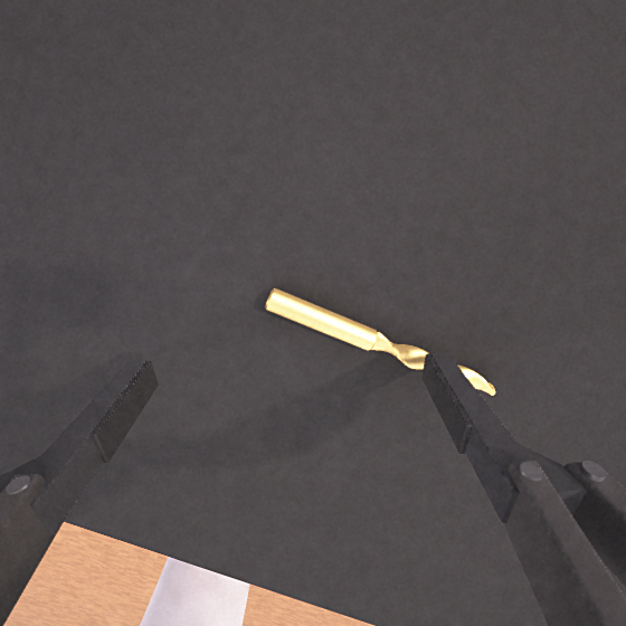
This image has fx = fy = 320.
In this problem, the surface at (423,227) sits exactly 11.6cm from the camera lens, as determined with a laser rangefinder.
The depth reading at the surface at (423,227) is 11.6cm.
